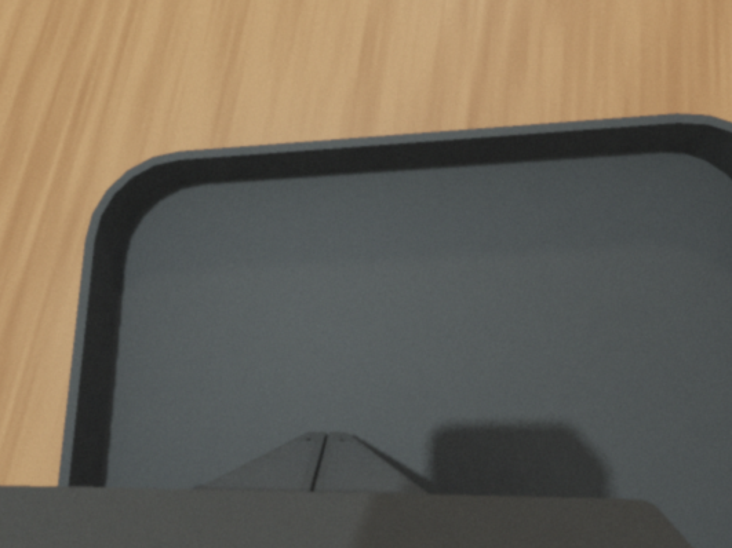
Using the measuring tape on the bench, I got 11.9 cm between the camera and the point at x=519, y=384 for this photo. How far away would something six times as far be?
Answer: 71.4 cm
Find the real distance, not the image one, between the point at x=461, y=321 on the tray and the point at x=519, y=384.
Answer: 2 cm
